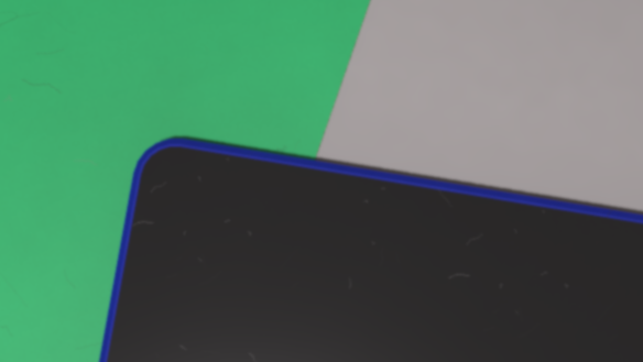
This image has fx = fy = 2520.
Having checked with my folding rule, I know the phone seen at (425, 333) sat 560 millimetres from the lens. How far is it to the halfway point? It works out to 280 millimetres.
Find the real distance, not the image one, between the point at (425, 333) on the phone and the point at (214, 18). 88 millimetres
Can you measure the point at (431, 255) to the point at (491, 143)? It comes to 31 millimetres.
